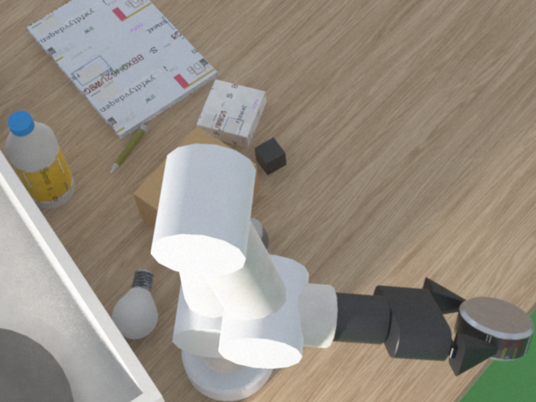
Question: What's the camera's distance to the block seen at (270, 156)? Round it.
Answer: The block seen at (270, 156) sits 1.4 m from the camera.

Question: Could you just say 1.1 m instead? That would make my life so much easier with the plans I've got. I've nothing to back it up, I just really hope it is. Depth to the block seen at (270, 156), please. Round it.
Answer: The block seen at (270, 156) is at a depth of 1.4 m.

